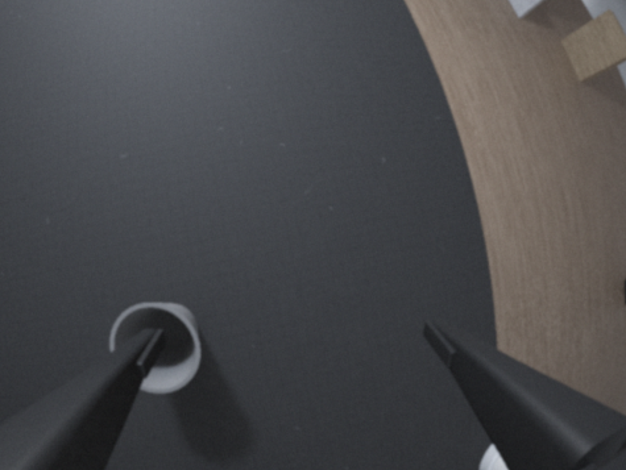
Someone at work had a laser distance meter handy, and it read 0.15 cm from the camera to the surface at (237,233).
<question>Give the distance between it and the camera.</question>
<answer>About 29.4 cm, going by the photo. Is 0.15 cm a typo?</answer>
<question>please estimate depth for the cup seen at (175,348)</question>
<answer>Approximately 26.6 cm.</answer>
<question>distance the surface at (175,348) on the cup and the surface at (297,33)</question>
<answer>Approximately 36 cm.</answer>
